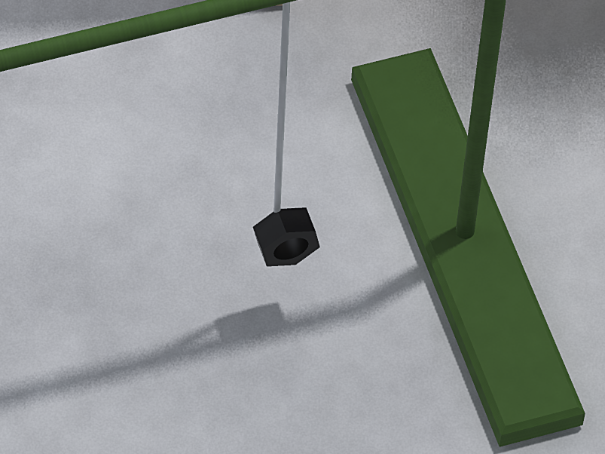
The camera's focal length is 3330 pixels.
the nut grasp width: 1.9 cm
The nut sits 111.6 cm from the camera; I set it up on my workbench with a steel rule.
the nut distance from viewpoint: 111.6 cm
